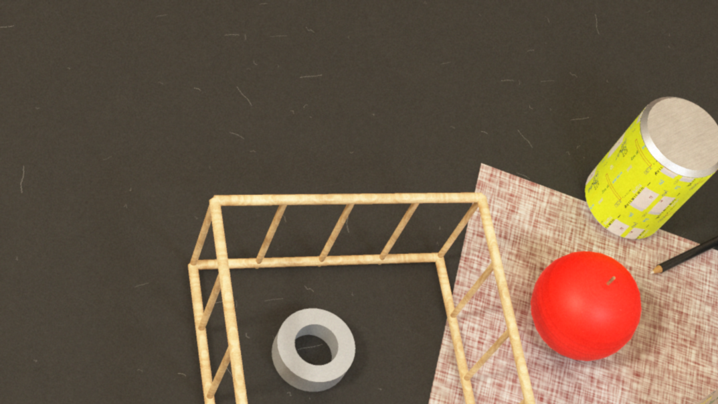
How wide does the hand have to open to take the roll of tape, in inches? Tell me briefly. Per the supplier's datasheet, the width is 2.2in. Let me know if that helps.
I'll go with the given 2.2in.
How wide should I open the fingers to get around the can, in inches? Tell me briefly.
2.8in
